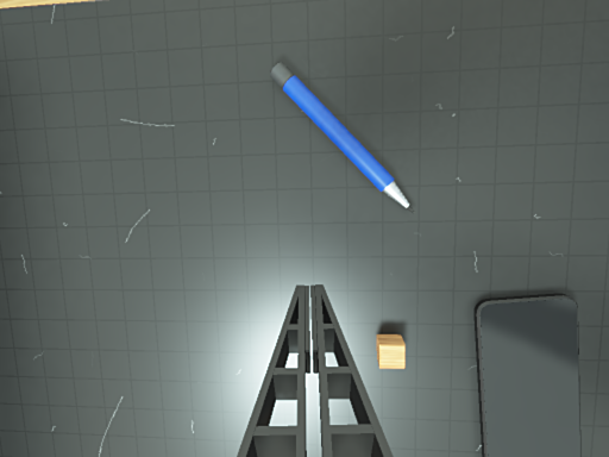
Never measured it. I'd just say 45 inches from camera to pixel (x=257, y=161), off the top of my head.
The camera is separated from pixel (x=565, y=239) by 9.6 inches.
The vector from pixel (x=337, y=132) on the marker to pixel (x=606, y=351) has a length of 10.3 inches.
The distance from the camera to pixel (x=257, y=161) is 10.2 inches.
